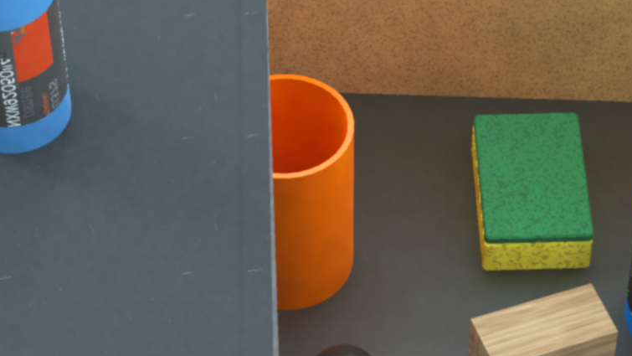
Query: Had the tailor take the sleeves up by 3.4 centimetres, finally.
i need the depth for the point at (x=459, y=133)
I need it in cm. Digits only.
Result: 136.9
